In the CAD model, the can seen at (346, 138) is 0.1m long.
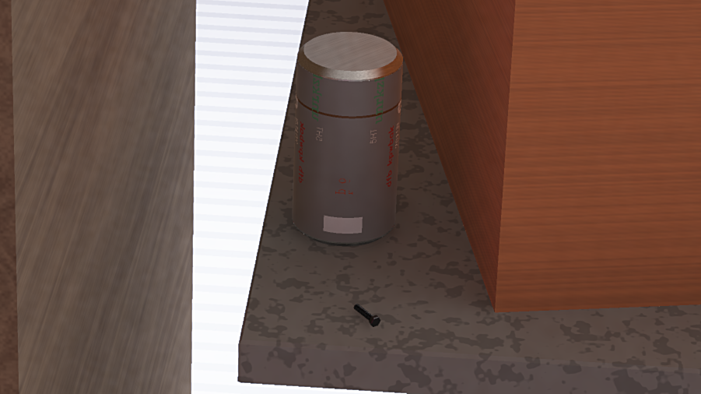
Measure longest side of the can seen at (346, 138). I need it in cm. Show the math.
True span = 10.0 cm (as stated)
So the length is 10.0 cm.
